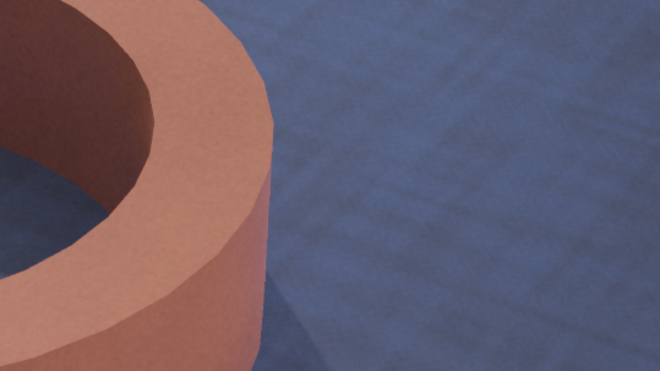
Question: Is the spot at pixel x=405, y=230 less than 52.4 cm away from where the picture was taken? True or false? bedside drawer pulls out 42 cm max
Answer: true

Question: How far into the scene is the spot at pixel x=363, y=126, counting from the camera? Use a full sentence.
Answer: Measured from the camera, the spot at pixel x=363, y=126 is 41.5 cm away.

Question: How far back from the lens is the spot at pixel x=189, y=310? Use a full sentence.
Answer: The scene depth at the spot at pixel x=189, y=310 is 34.6 cm.

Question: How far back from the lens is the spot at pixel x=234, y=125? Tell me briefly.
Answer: The depth of the spot at pixel x=234, y=125 is 36.8 cm.

